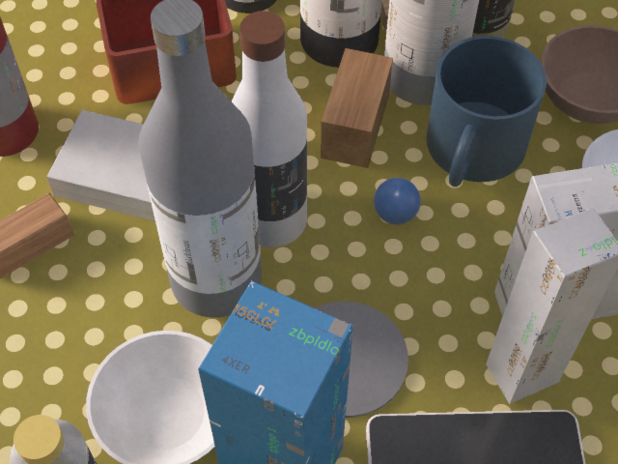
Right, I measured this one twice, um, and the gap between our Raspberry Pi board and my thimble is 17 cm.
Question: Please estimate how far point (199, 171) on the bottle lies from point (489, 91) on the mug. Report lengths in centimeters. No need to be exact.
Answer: approx. 36 cm

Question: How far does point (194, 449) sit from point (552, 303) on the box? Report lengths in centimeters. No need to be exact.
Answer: approx. 28 cm

